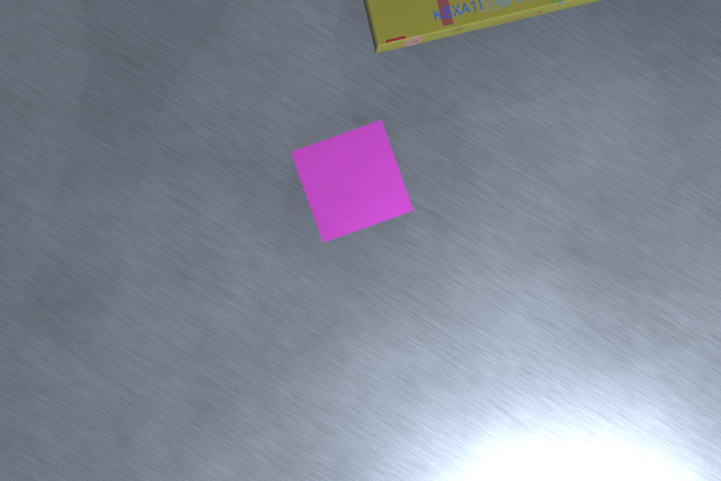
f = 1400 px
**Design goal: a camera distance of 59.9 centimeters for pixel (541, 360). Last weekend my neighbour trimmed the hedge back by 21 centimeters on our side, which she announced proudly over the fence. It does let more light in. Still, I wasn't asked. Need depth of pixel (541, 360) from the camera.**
Approximately 65.1 centimeters.

